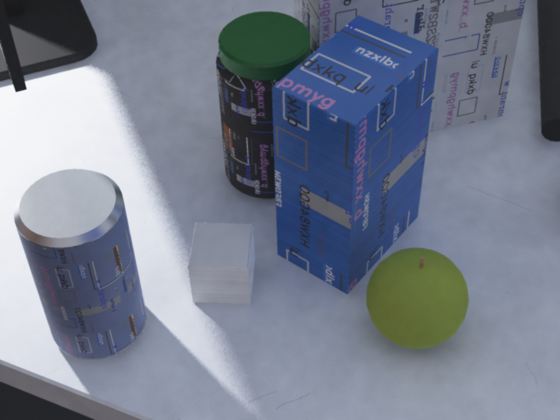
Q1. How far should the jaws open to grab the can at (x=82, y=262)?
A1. 6.3 cm

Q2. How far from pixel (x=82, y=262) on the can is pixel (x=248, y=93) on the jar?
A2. 17.5 cm

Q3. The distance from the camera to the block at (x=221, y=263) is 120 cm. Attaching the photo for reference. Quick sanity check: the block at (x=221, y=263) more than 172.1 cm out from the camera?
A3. nope

